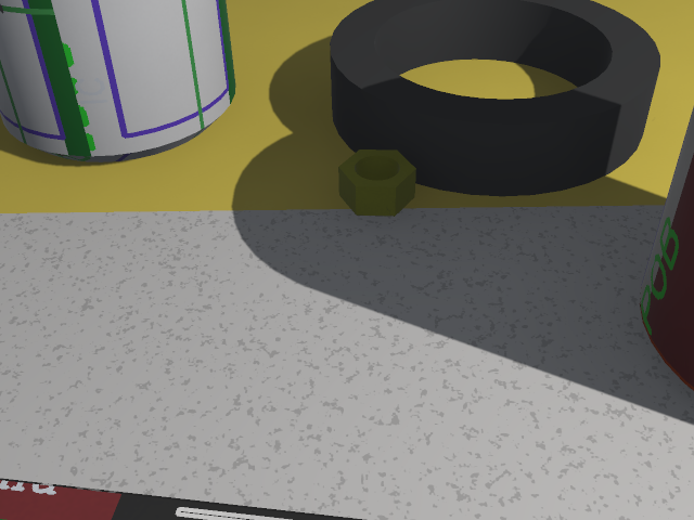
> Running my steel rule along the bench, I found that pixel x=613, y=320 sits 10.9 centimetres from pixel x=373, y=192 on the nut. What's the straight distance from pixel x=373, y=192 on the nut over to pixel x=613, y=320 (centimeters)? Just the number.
10.9
